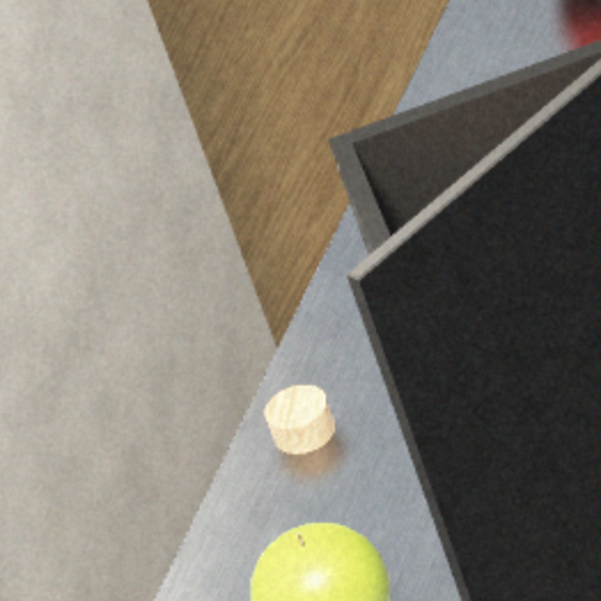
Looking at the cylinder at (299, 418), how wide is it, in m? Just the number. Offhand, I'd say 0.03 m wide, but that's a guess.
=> 0.04
